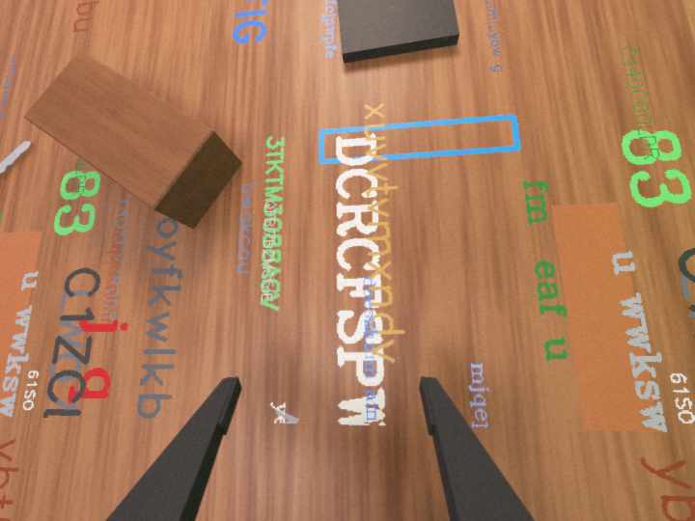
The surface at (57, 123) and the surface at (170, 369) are 0.155 meters apart.
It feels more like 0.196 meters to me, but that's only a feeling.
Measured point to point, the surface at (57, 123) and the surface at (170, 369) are 0.155 meters apart.
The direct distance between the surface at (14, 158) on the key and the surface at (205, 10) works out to 0.173 meters.
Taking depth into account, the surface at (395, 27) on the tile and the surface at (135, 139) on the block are 0.171 meters apart.
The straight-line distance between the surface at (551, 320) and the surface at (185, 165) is 0.209 meters.
